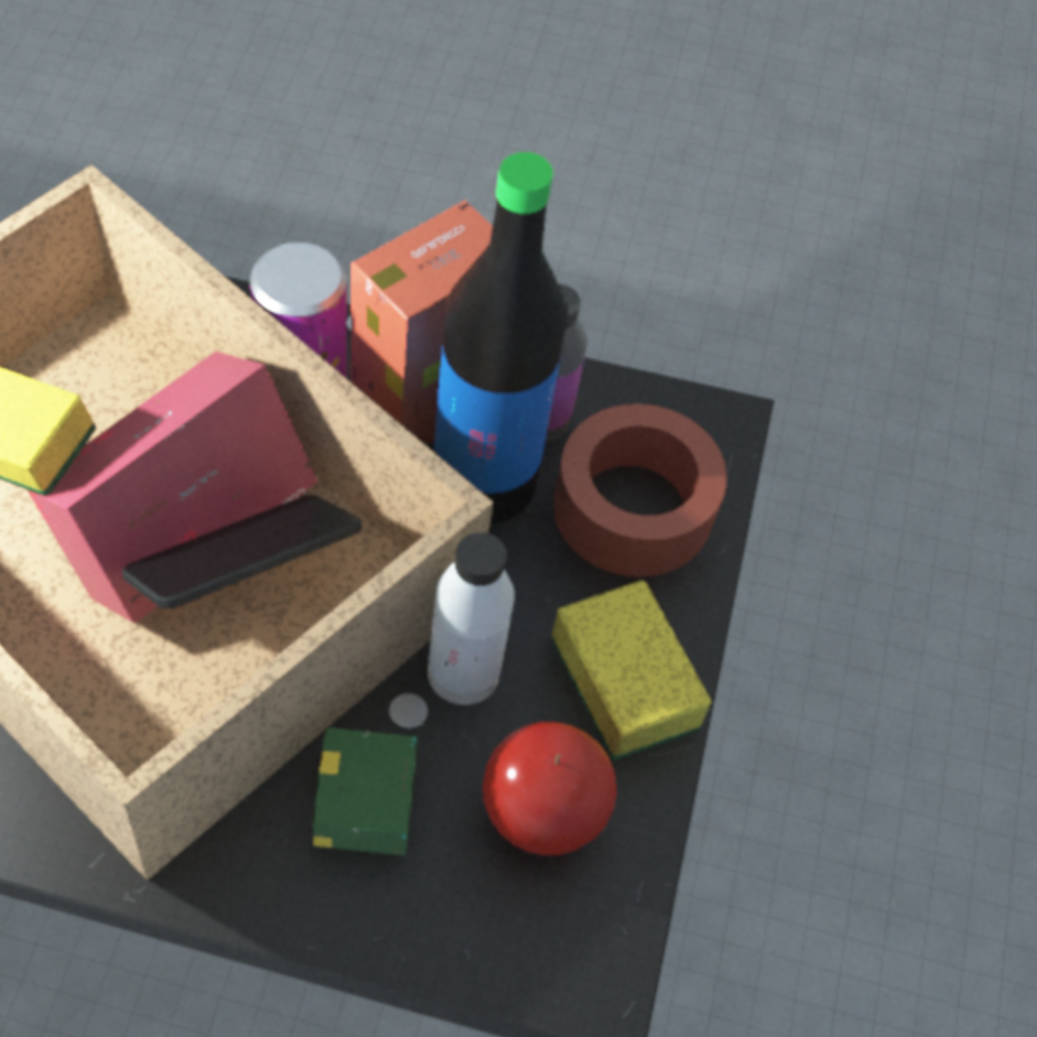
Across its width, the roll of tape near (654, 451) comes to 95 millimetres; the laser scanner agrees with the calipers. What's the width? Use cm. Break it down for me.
Actual span = 9.5 cm (your figure)
No estimate is needed, so the answer is 9.5 cm.
